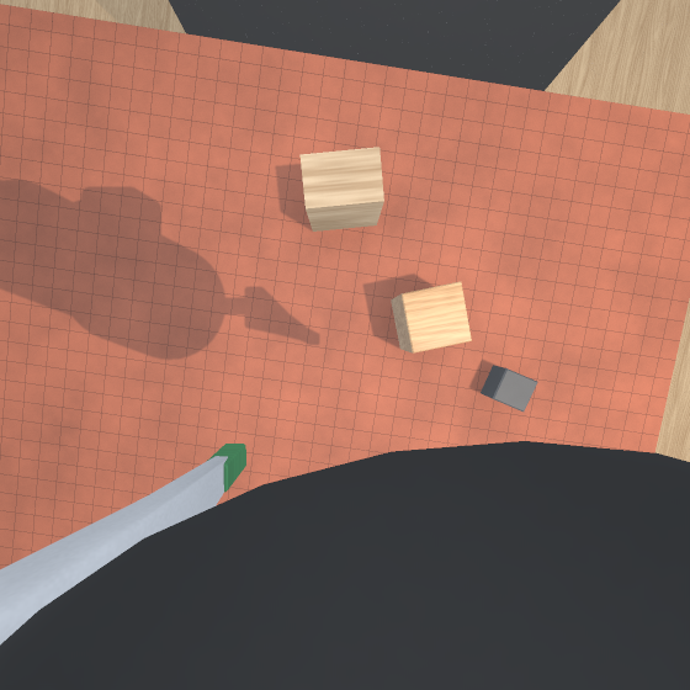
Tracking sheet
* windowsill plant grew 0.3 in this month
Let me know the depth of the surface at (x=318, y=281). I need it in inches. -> 9.6
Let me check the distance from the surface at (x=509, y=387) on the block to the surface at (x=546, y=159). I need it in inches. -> 8.2
